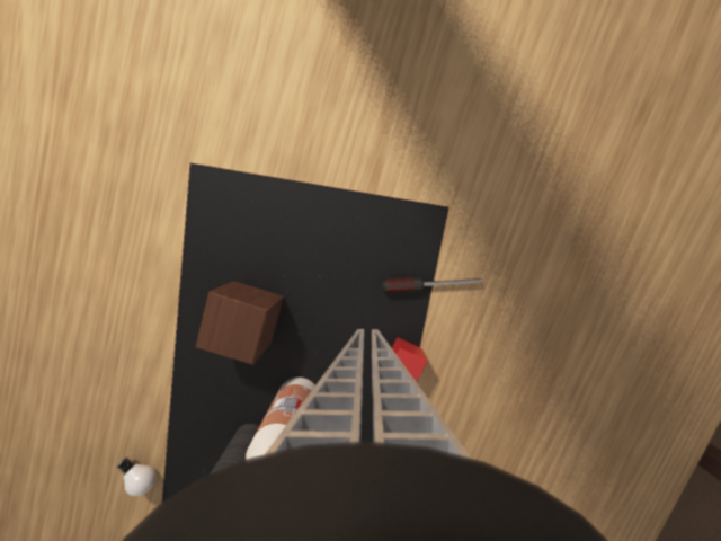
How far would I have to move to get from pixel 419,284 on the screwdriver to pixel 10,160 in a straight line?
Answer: Approx. 439 mm
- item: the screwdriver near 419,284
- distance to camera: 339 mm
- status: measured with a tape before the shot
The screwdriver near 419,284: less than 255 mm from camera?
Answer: No
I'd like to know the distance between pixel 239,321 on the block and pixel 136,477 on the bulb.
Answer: Approx. 257 mm
